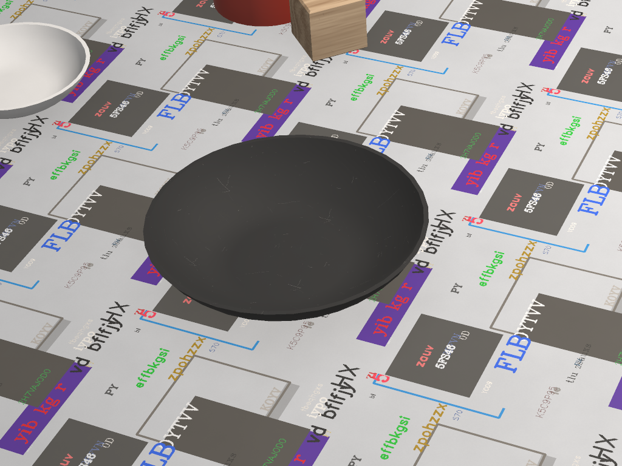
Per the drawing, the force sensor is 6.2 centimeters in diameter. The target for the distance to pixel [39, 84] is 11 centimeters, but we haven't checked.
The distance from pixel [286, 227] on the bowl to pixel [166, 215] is 7.8 centimeters.
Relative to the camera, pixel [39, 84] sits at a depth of 122 centimeters.
